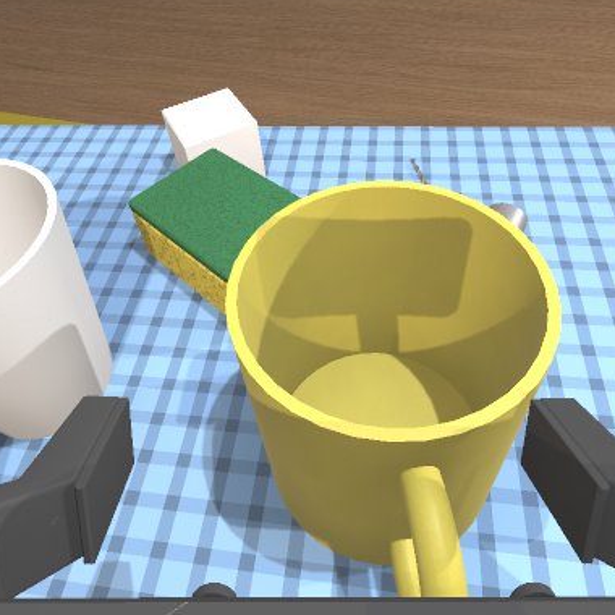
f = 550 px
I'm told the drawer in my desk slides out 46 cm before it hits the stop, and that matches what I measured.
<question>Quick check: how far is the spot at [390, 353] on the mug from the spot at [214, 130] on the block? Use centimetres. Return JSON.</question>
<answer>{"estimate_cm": 15.5}</answer>
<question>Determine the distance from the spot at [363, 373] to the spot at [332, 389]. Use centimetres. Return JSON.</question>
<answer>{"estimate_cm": 1.5}</answer>
